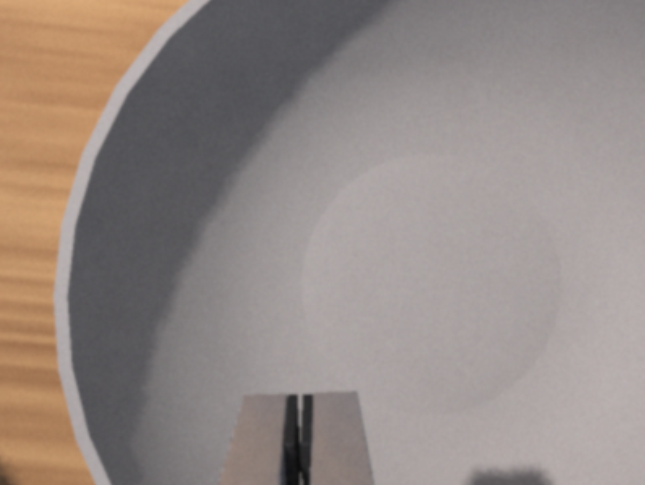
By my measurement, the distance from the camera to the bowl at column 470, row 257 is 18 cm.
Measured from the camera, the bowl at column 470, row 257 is 18 cm away.
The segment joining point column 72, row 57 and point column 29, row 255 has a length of 4 cm.
